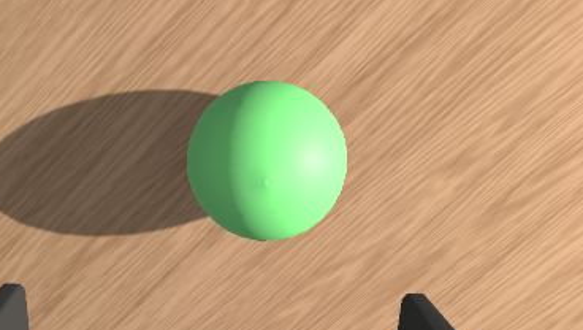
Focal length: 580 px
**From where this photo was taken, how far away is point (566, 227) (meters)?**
It's about 0.302 m away.

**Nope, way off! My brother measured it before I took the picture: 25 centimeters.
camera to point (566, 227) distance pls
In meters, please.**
Based on your figure, 0.25 m.

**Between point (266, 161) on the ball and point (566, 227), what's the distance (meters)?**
I get 0.14 m.

